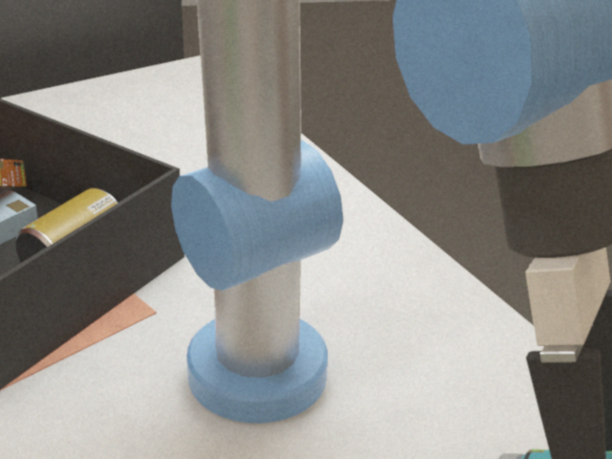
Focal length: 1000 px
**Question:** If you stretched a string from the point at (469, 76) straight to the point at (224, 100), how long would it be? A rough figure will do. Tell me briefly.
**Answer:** 31 cm or so.

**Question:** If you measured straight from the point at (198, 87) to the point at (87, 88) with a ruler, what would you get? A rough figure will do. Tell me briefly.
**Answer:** Straight line: 17 cm.

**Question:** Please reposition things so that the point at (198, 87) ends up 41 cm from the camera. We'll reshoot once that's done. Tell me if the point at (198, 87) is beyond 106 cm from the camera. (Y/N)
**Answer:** Y.

